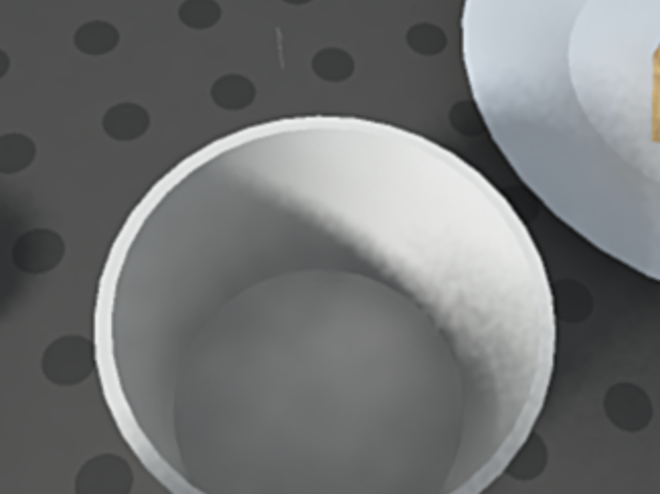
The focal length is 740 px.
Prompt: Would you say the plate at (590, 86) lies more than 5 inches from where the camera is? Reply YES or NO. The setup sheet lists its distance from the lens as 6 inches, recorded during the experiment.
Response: YES.

